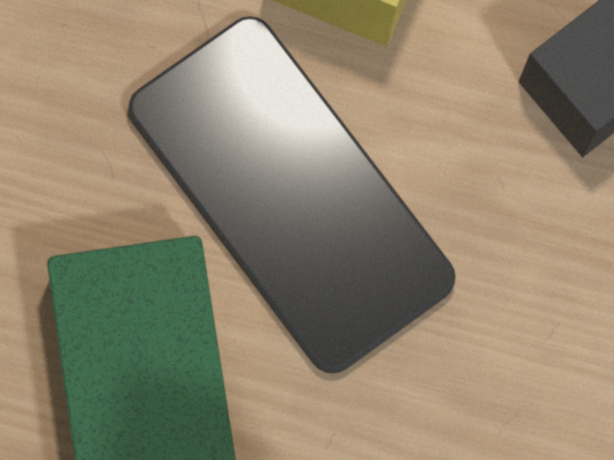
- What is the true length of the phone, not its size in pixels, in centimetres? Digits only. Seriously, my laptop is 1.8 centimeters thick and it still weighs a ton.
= 14.7
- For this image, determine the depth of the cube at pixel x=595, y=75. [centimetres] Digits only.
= 119.6
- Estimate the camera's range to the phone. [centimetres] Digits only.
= 122.1
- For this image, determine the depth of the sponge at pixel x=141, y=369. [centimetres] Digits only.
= 118.1
